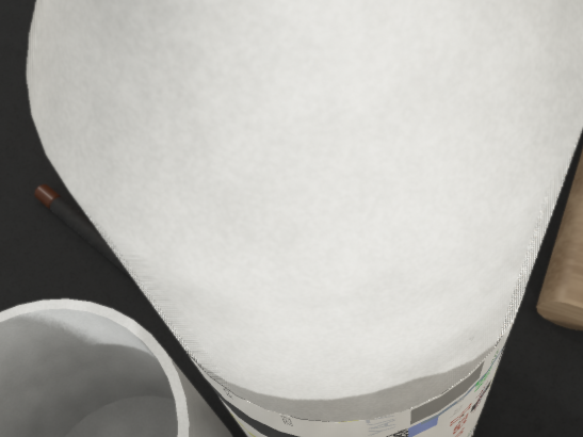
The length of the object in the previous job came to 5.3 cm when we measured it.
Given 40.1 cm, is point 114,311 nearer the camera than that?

Yes

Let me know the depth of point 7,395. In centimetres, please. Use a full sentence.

The camera sees point 7,395 at a depth of 29.5 cm.

